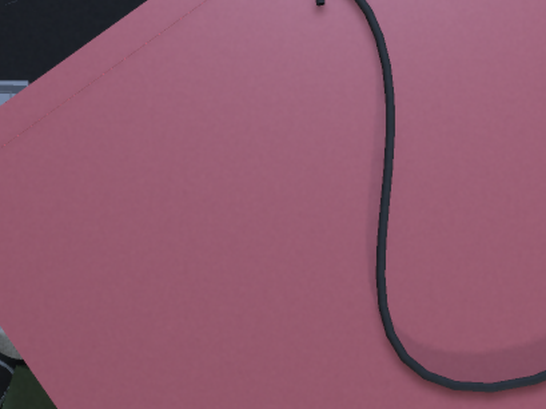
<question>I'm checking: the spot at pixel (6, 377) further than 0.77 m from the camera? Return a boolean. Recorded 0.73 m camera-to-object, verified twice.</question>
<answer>false</answer>
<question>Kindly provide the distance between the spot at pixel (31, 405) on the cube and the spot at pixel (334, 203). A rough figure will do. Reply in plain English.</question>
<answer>It comes to 0.39 m.</answer>
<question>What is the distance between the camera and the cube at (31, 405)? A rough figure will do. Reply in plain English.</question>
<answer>The camera is 0.7 m from the cube at (31, 405).</answer>
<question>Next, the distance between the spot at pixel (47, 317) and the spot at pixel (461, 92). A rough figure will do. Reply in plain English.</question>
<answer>It comes to 0.16 m.</answer>
